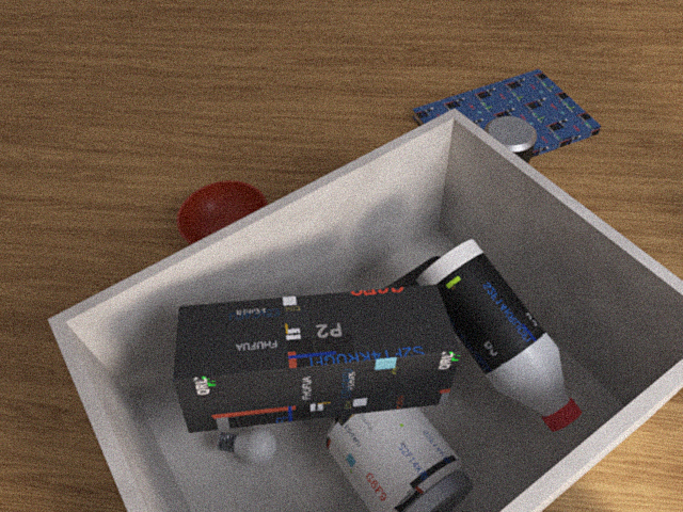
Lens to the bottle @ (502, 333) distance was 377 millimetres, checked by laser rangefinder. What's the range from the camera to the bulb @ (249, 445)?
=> 407 millimetres
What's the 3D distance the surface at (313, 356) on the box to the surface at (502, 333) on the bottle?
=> 134 millimetres
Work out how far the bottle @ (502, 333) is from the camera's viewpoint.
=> 377 millimetres
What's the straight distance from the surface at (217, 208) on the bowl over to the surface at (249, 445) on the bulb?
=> 259 millimetres
